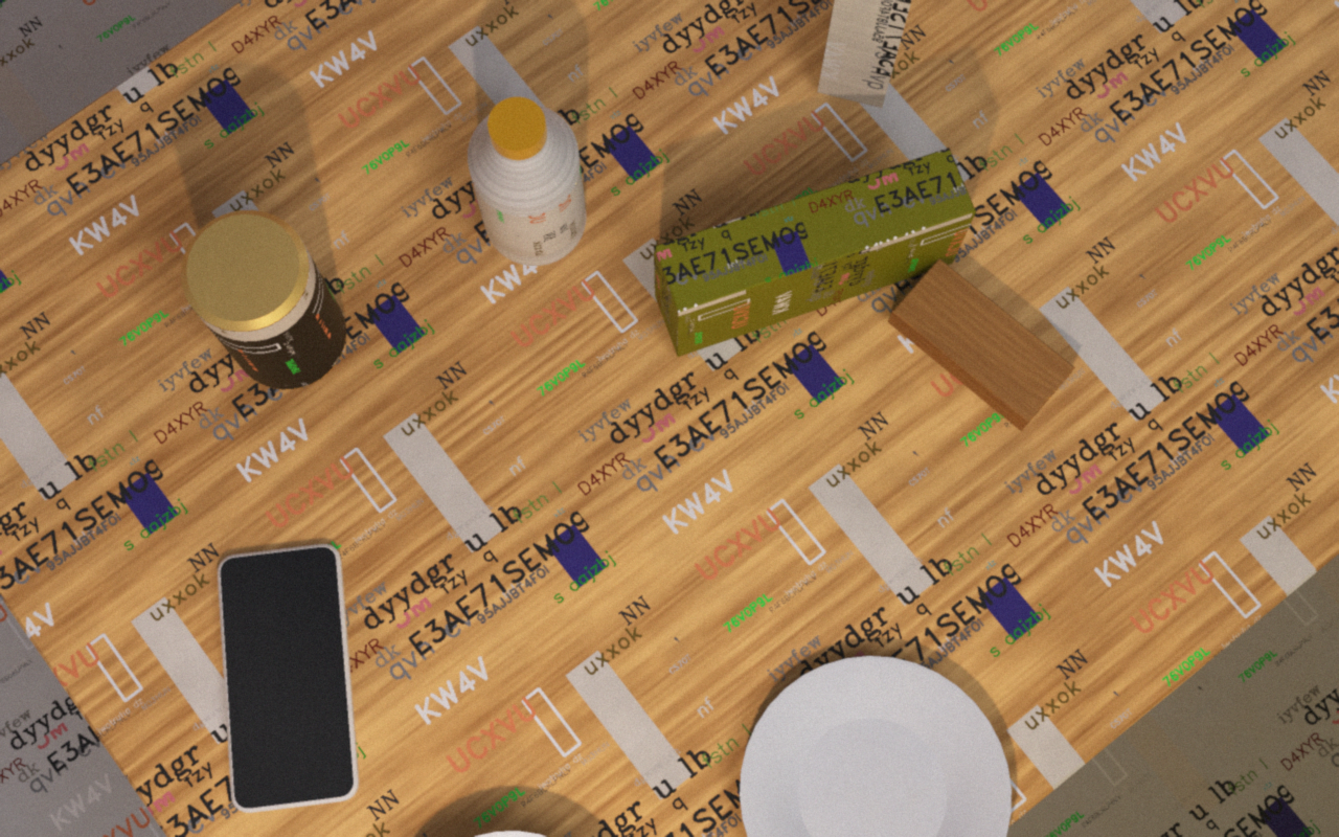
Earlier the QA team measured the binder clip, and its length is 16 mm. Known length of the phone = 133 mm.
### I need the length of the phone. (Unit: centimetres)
13.3 centimetres

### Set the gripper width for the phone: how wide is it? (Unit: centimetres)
About 6.4 centimetres

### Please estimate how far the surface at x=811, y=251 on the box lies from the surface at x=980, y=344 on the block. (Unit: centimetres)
About 11.6 centimetres

